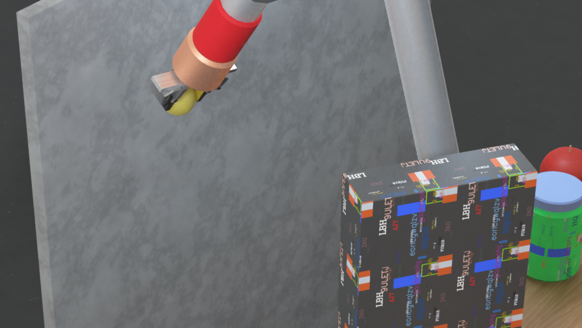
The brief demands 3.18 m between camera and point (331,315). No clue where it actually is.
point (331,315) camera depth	2.7 m
